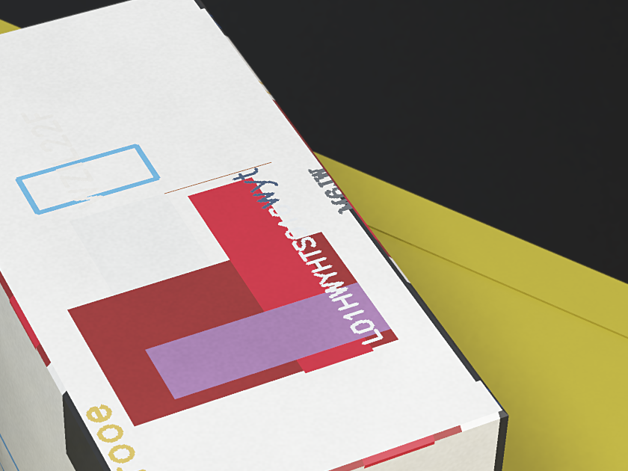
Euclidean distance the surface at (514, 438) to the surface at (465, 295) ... 4.2 centimeters
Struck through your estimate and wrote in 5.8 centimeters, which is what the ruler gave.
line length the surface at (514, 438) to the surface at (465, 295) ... 5.8 centimeters
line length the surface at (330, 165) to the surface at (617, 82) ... 297.1 centimeters
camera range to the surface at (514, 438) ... 62.7 centimeters
